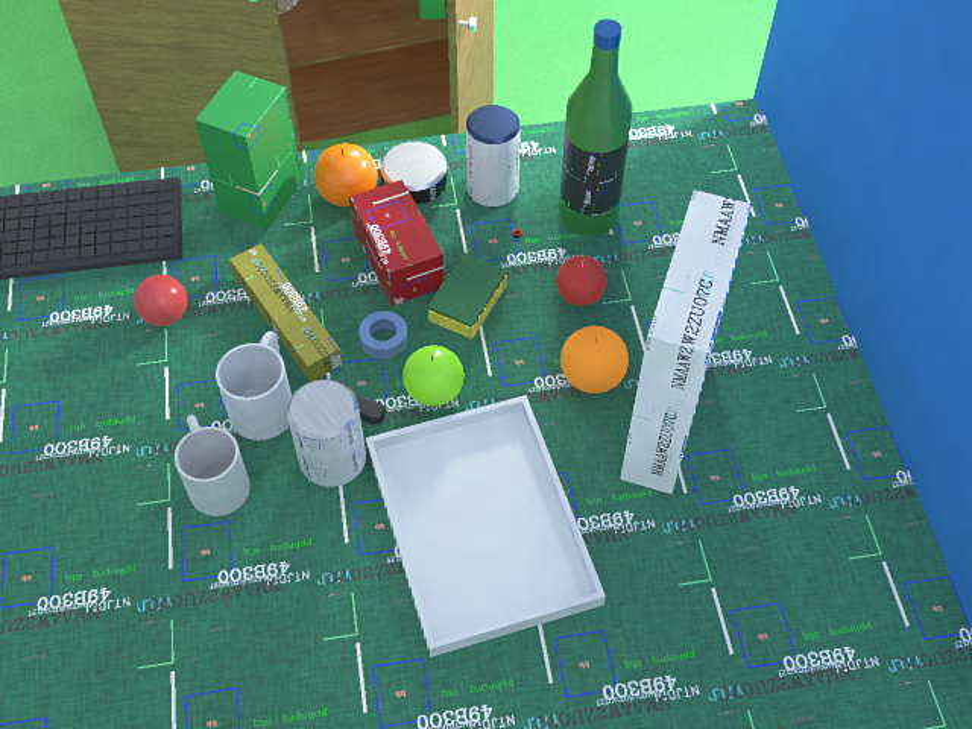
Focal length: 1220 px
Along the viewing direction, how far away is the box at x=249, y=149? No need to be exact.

About 1.4 m.

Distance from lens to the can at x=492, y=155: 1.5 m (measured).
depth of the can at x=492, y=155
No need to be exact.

1.5 m.

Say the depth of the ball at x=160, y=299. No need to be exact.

About 1.4 m.

